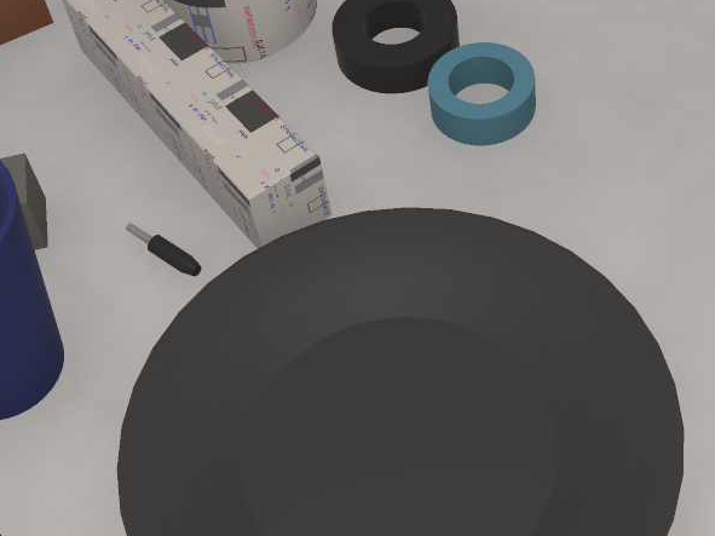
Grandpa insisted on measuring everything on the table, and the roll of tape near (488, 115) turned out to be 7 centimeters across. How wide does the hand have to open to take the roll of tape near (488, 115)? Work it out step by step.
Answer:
Real size = 7.0 cm (given)
No estimate is needed, so the answer is 7.0 cm.
